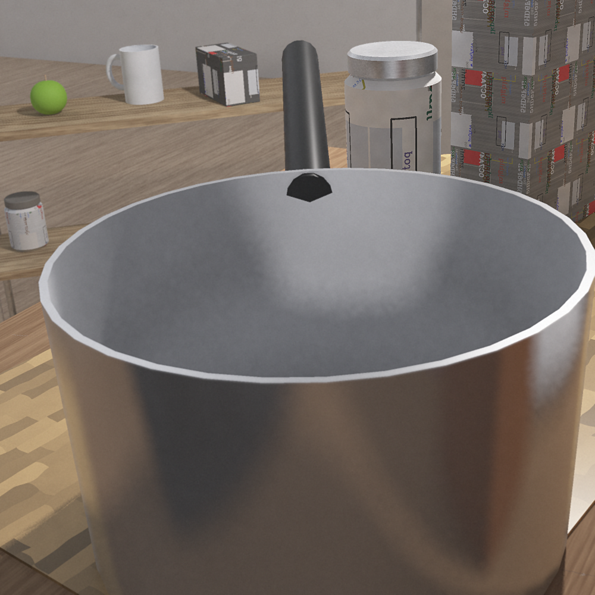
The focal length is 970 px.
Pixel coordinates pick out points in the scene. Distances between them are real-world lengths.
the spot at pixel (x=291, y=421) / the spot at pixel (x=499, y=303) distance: 7.1 inches
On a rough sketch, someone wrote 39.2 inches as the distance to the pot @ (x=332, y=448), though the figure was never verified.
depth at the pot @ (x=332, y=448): 11 inches
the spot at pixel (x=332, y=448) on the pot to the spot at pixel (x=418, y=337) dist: 7.7 inches
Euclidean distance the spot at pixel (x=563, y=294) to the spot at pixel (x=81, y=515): 8.6 inches
